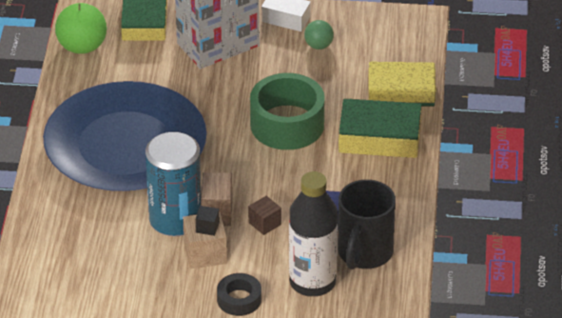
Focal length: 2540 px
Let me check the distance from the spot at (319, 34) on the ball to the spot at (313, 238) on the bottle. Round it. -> 46 cm
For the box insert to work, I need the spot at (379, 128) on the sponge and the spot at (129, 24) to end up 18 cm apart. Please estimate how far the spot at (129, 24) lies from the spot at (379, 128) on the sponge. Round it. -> 40 cm
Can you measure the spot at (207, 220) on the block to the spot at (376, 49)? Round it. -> 46 cm
